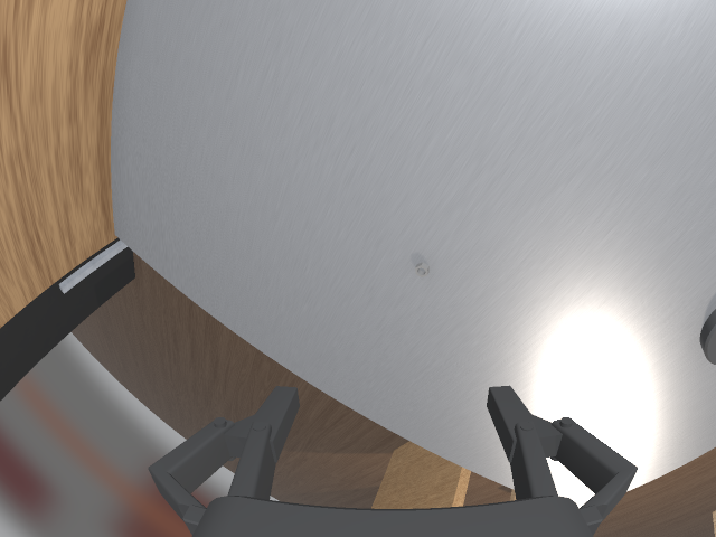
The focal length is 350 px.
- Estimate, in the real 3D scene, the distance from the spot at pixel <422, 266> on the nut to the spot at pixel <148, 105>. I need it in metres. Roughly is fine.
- approx. 0.41 meters
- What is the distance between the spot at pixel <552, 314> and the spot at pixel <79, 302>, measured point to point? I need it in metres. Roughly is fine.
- approx. 2.08 meters
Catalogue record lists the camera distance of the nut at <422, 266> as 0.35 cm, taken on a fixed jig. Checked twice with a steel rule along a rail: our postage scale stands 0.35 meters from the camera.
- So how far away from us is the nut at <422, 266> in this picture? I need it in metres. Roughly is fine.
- That 0.35 cm doesn't fit this picture. I'd estimate 0.35 meters.
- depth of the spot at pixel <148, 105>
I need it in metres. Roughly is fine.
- approx. 0.39 meters
